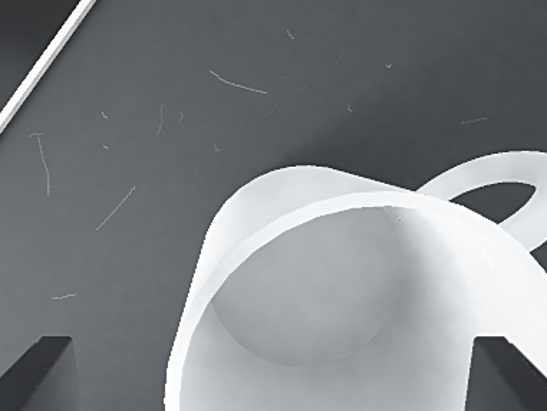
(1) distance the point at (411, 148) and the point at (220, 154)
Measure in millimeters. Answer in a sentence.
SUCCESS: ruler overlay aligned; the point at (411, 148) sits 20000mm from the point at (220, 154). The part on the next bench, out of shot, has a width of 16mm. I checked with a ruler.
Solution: 20000mm can't be right. It looks like about 82mm.
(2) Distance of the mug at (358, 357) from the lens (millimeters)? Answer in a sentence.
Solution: It's roughly 221mm from the lens.
